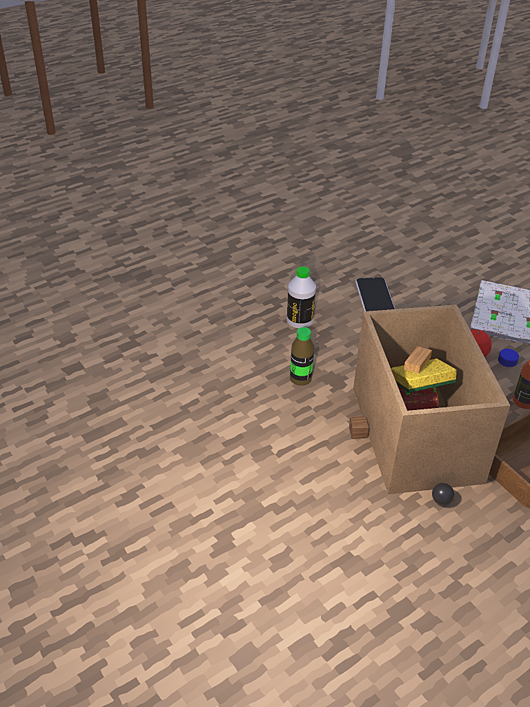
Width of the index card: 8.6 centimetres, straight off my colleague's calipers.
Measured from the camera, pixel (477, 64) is 319 centimetres away.
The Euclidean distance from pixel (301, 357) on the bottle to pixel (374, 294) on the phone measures 40 centimetres.
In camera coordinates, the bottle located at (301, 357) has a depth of 173 centimetres.
